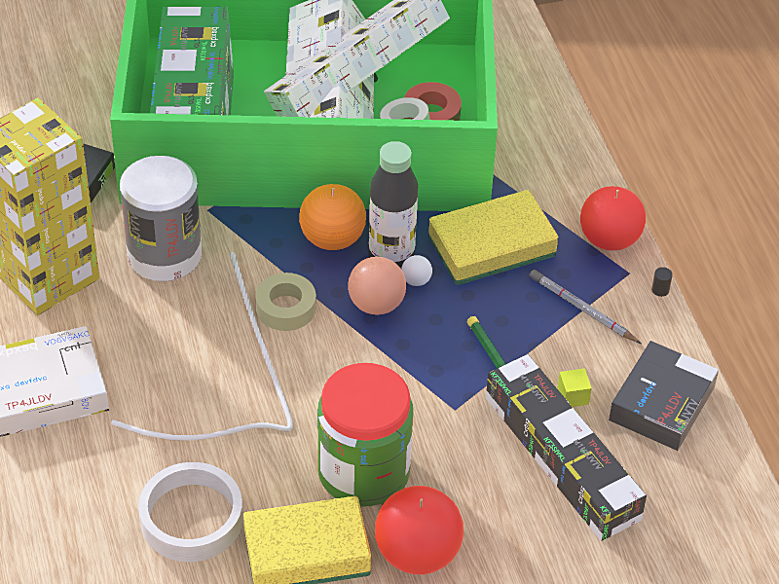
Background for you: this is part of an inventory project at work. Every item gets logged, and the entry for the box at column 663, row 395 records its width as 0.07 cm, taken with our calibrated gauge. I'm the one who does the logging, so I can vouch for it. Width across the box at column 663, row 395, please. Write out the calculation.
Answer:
0.07 cm can't be right, so I'll go by the picture.
Distance ~ 189.7 cm
Opposite edges: (626, 378), (700, 411)
Size in the image = sqrt((700 - 626)**2 + (411 - 378)**2) = 81 px
Focal length ~ 2030 px
True size = distance * size in the image / focal length = 189.7 * 81 / 2030 = 7.6 cm
